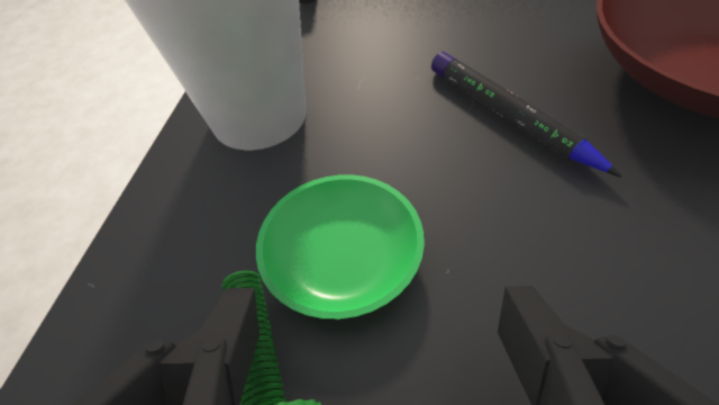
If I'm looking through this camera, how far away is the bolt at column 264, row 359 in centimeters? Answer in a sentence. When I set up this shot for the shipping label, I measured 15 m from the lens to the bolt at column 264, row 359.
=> About 15.3cm, going by the photo. Is 15 m a typo?
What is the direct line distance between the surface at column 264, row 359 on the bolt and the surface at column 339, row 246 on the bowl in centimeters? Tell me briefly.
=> approx 6.5cm
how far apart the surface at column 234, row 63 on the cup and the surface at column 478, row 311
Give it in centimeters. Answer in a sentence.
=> I get 15.6cm.
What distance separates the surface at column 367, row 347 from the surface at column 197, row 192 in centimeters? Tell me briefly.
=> Around 12.8cm.
